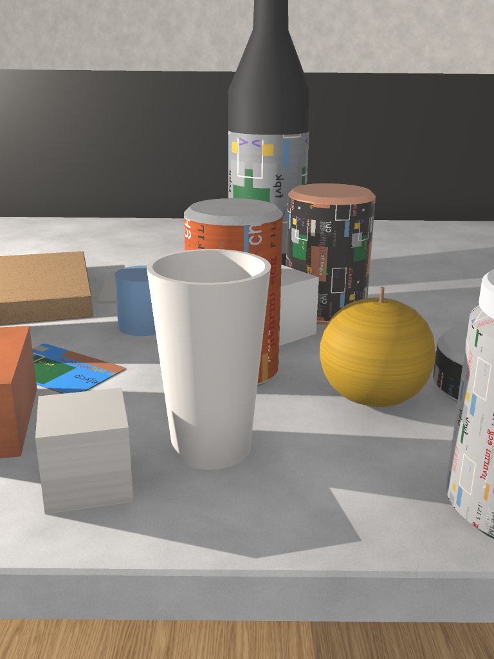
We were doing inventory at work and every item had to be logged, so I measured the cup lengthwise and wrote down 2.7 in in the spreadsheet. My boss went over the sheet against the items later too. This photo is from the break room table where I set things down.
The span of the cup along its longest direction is 2.7 in.
